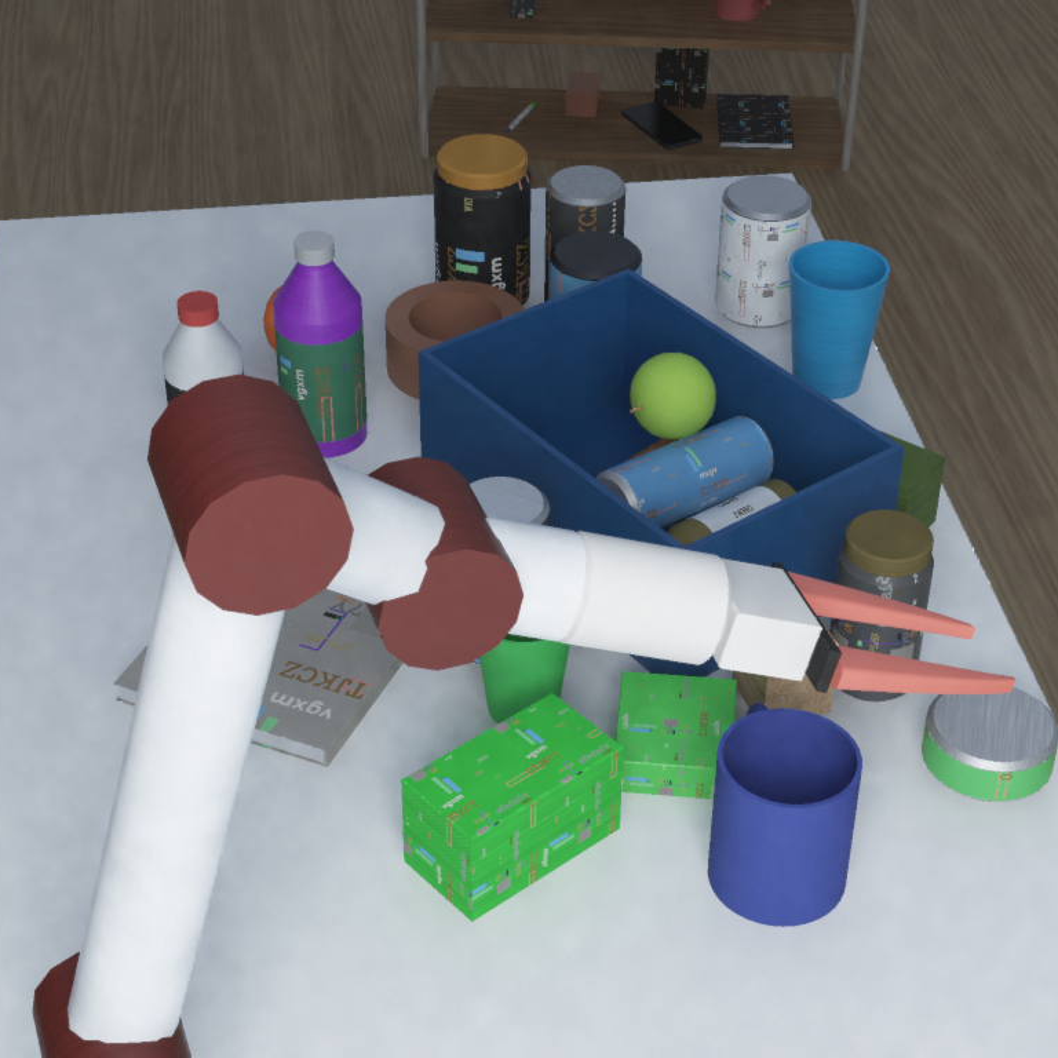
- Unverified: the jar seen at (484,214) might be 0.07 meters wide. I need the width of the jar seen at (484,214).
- Around 0.08 meters across.
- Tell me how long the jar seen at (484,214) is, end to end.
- Around 0.12 meters, longest side.
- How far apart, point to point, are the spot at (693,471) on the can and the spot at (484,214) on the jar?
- Straight line: 0.37 meters.
